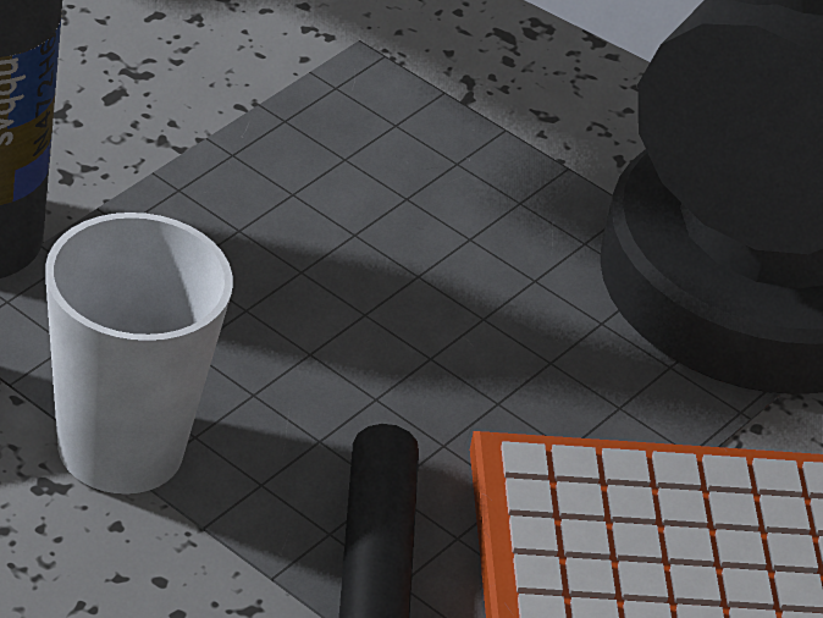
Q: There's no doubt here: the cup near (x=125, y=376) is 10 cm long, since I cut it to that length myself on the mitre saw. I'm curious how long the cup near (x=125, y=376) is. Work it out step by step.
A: Physical size = 10.0 cm (as stated)
Answer: 10.0 cm
